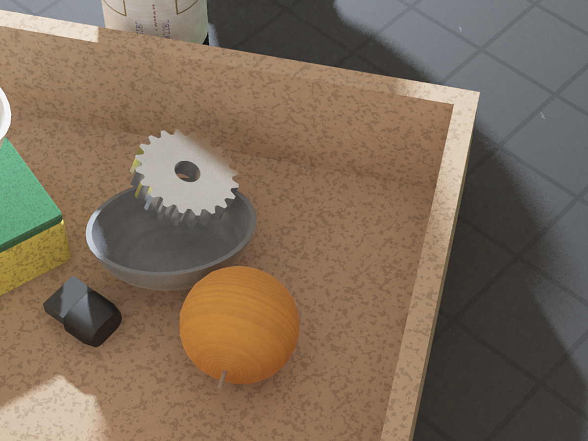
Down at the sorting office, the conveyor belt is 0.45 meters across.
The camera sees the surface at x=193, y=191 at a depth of 0.684 meters.
